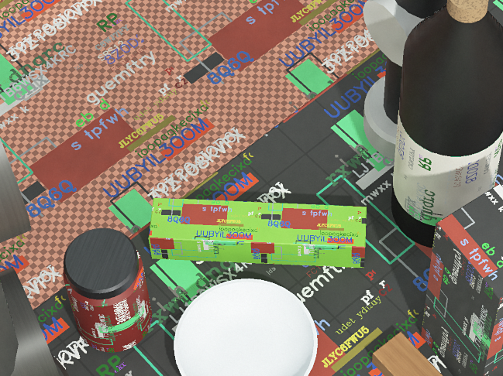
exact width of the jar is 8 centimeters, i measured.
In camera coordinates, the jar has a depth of 162 centimeters.
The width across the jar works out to 8 centimeters.
